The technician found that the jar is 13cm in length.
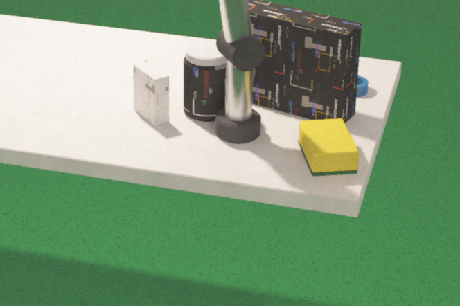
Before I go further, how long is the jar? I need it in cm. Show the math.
Actual span ≈ 13.0 cm, as given
So the length is 13.0 cm.
